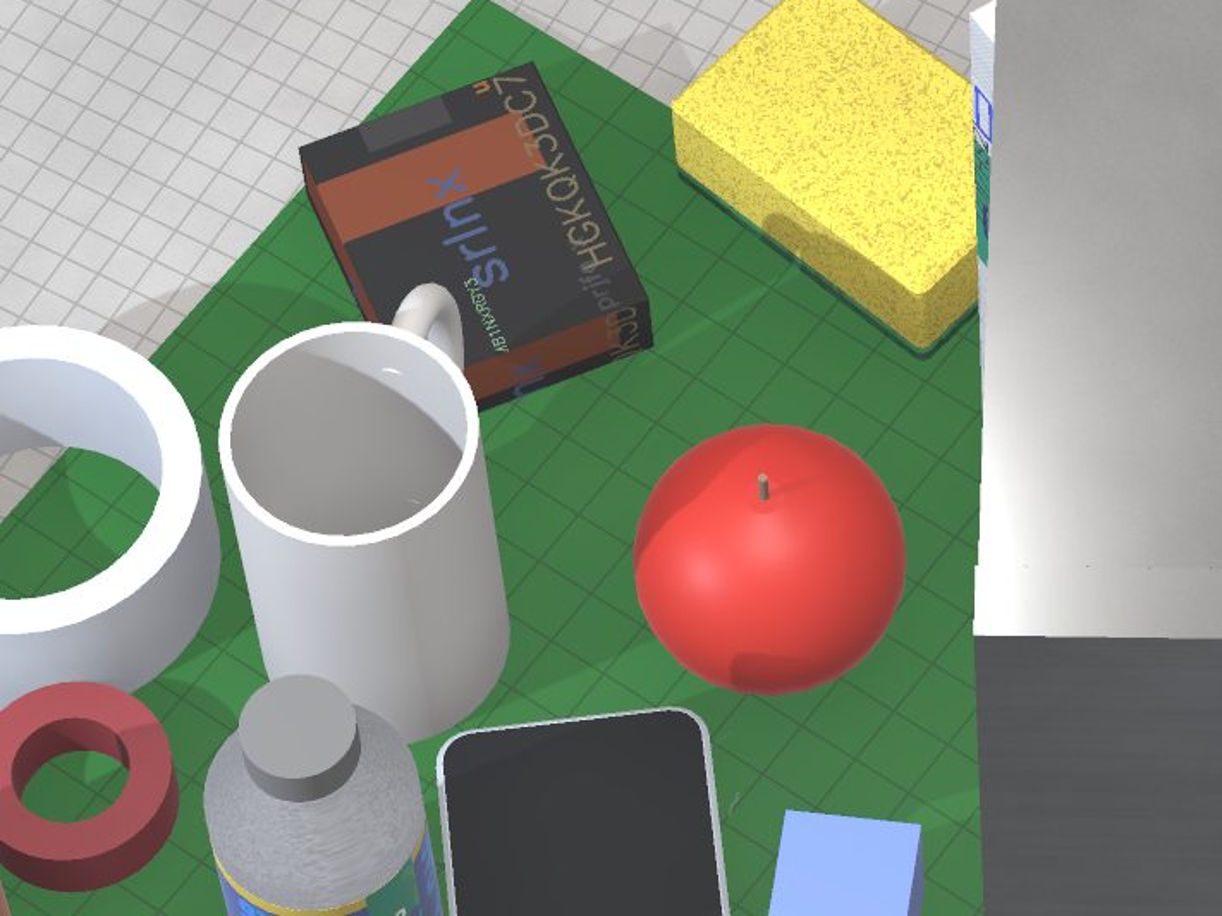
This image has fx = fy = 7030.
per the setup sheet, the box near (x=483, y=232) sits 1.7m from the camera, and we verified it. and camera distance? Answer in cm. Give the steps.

Distance ≈ 170.0 cm, as given
There's nothing to calculate: the depth is 170.0 cm.
